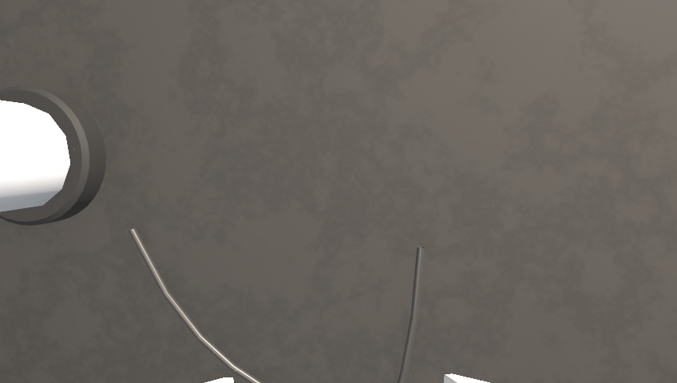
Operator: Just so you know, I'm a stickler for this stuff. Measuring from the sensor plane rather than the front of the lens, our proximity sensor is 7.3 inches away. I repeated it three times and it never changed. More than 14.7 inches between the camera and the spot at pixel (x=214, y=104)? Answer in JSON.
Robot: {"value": false}
